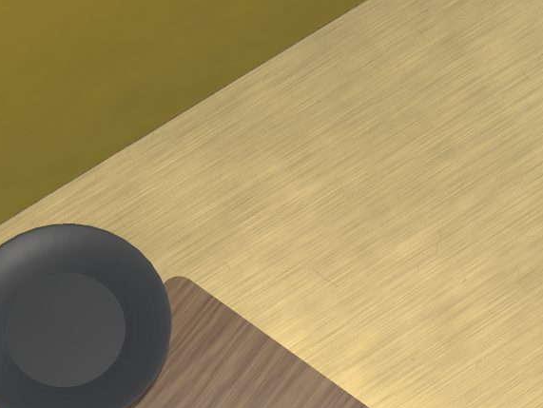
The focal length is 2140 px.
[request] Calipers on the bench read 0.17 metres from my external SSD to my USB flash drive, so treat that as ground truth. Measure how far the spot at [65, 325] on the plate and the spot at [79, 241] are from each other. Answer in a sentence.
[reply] The straight-line distance between the spot at [65, 325] on the plate and the spot at [79, 241] is 0.07 metres.
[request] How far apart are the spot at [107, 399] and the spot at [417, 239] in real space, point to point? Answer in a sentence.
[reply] The straight-line distance between the spot at [107, 399] and the spot at [417, 239] is 0.27 metres.
